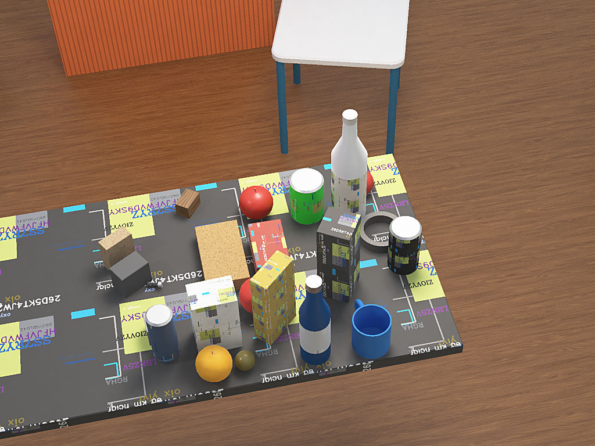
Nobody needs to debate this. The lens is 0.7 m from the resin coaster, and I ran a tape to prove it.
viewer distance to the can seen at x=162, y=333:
2 m
